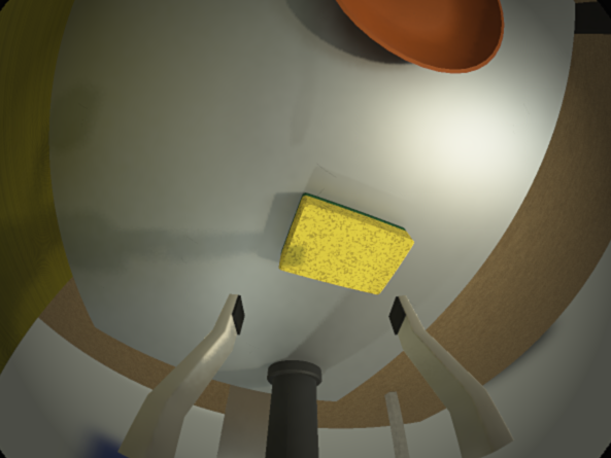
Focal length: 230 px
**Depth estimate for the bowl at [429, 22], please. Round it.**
0.11 meters

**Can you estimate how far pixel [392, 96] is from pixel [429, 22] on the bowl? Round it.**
0.08 meters

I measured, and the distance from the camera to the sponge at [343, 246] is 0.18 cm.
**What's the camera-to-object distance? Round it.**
0.18 cm can't be right. It looks like about 0.18 meters.

